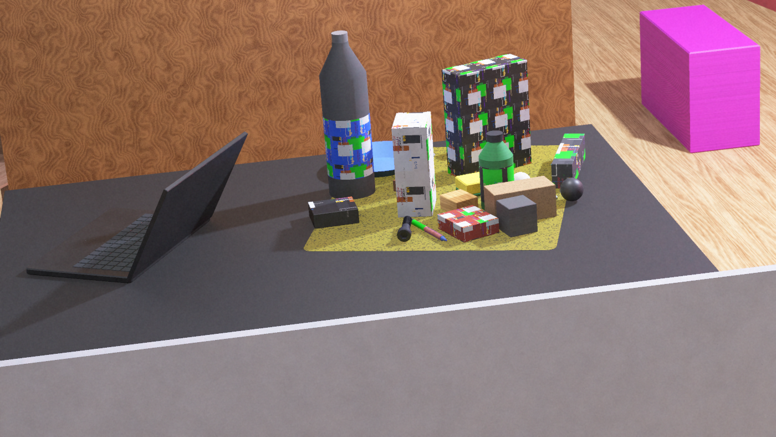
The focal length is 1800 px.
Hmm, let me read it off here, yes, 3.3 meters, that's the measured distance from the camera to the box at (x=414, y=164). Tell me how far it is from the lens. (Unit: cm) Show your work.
Depth ≈ 330.0 cm (from the question)
Answer: 330.0 cm
